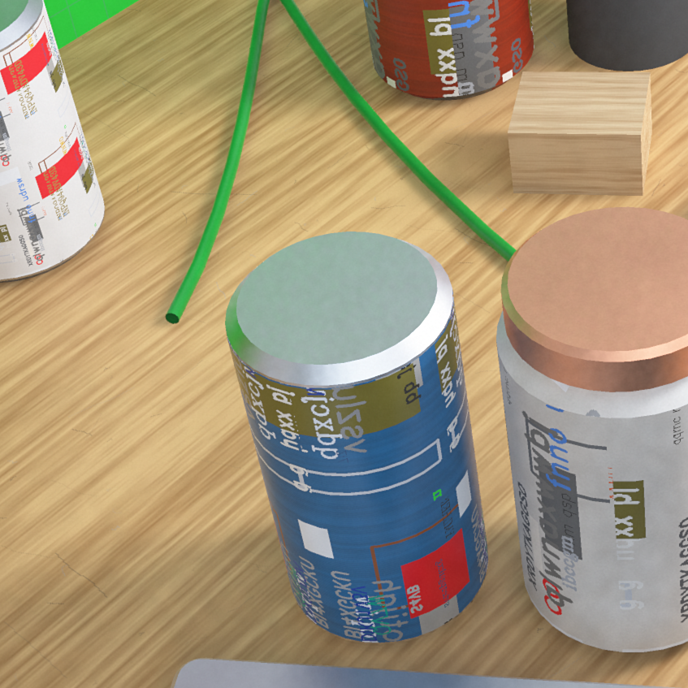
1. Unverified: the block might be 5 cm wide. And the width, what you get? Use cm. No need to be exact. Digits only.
6
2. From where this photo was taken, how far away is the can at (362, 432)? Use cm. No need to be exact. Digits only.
48
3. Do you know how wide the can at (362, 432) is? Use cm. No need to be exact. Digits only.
6
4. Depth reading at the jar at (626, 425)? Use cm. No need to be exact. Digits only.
46
